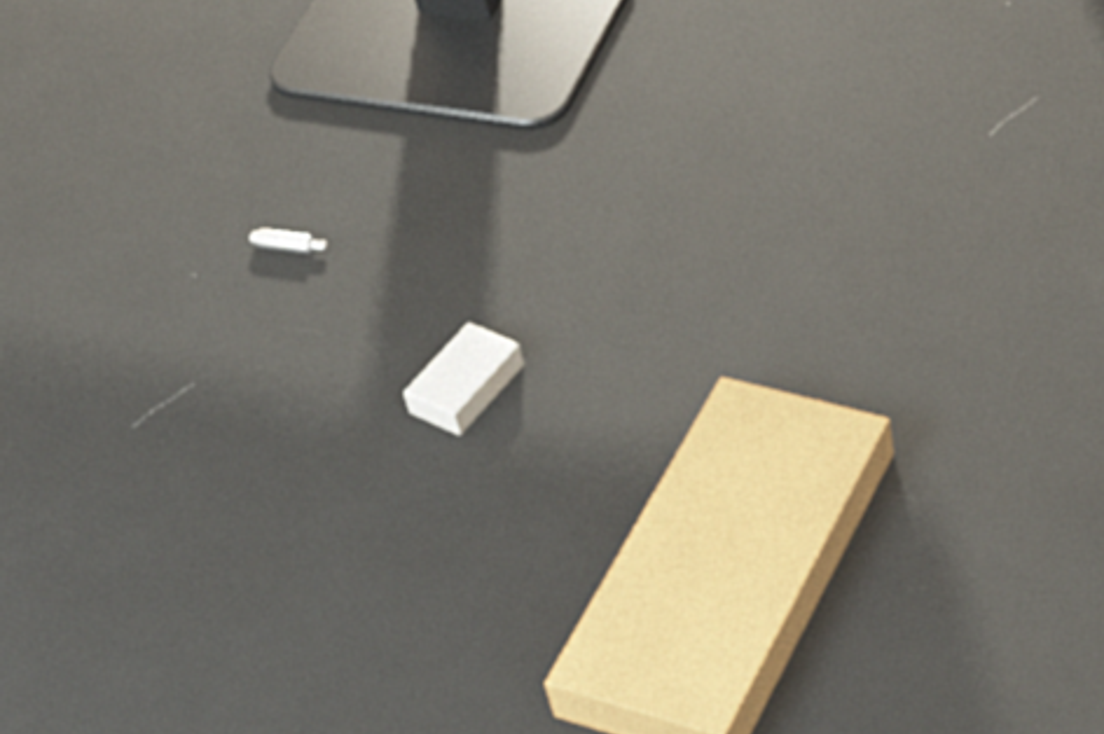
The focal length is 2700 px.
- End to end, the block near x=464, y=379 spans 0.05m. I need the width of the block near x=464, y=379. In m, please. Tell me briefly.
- 0.03m
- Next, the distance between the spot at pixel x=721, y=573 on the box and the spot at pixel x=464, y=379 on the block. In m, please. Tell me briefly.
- Straight line: 0.17m.
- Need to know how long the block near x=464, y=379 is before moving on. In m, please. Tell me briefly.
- The stated value is 0.05m.
